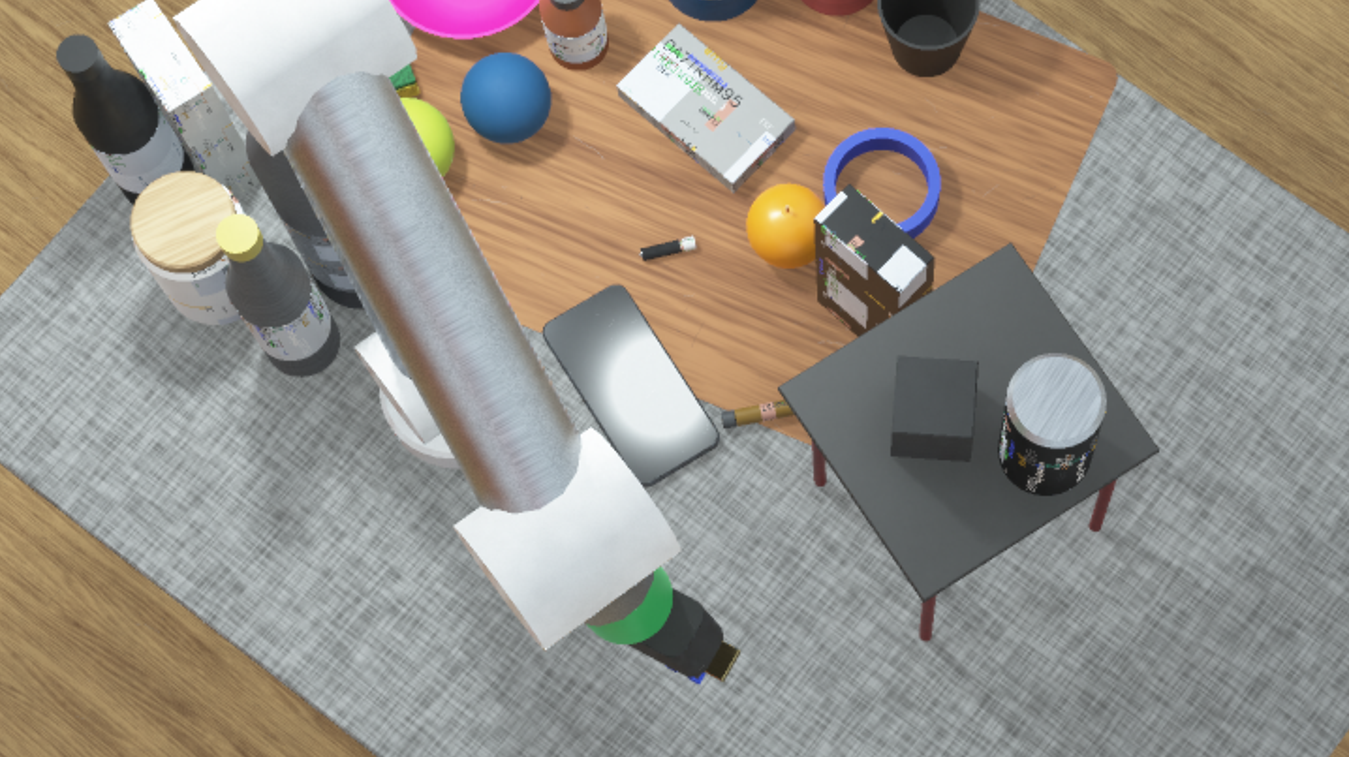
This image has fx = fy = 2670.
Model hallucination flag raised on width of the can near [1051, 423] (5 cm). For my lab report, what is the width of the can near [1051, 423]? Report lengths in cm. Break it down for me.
Distance ≈ 175.2 cm
Endpoints: (1004, 412), (1097, 436)
Span in pixels = √((1097 − 1004)² + (436 − 412)²) = 96 px
Physical span = distance × span in pixels / focal length = 175.2 × 96 / 2670 = 6.3 cm
